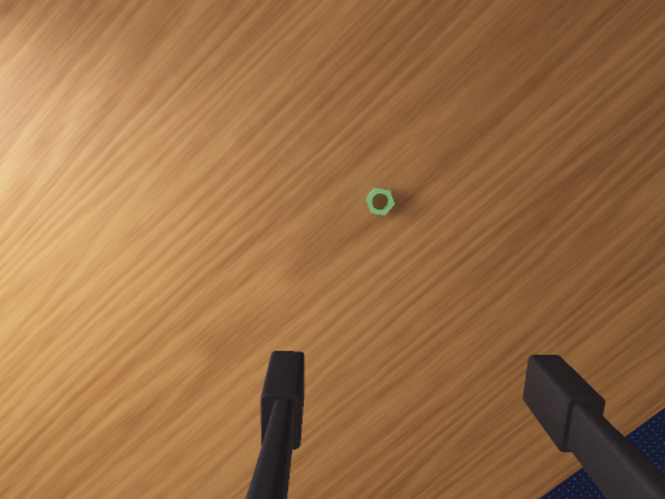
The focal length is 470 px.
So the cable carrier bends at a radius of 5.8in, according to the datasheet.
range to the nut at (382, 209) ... 14.2in
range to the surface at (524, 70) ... 13.7in
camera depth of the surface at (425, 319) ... 15.2in
